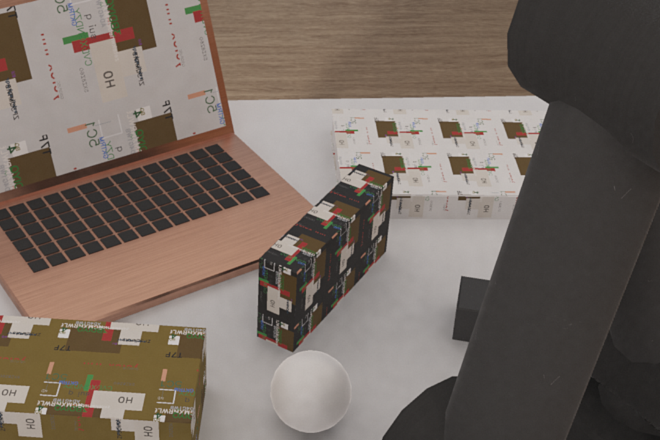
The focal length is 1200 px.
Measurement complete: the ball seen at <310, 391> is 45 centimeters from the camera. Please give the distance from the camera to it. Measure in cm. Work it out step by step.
Depth ≈ 45.0 cm (from the question)
So the depth is 45.0 cm.
